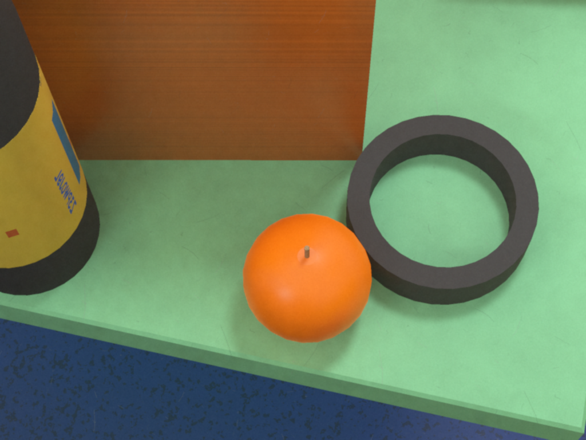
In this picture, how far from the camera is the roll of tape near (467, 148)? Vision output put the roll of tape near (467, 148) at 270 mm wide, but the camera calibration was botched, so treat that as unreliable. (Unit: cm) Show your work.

Real size ~ 9.8 cm
Endpoints: (347, 191), (534, 228)
Apparent size = sqrt((534 - 347)**2 + (228 - 191)**2) = 191 px
Focal length ~ 1150 px
Distance from the camera = focal length * real size / apparent size = 1150 * 9.8 / 191 = 59.0 cm
